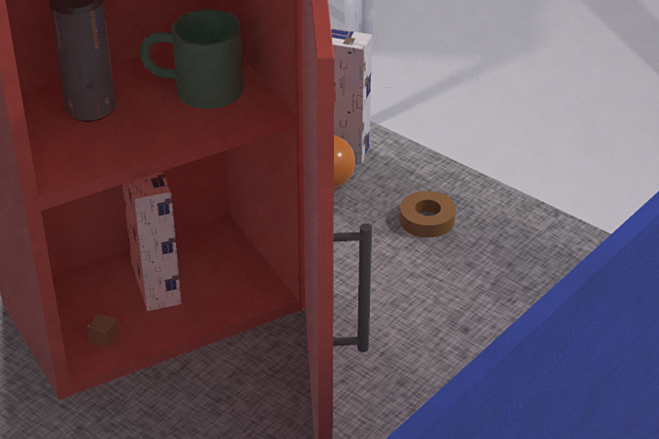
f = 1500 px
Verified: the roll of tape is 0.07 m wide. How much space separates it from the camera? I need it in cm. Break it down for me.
True size = 7.0 cm (from the question)
Opposite edges: (399, 214), (454, 214)
Apparent size = 454 - 399 = 55 px
Distance = focal length × true size / apparent size = 1500 × 7.0 / 55 = 190.9 cm
